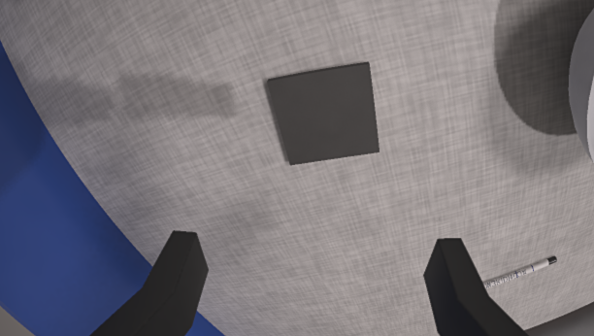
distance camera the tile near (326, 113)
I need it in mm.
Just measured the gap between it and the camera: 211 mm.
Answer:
211 mm
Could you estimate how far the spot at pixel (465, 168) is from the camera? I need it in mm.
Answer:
232 mm
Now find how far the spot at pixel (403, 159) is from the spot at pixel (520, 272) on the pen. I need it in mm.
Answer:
228 mm
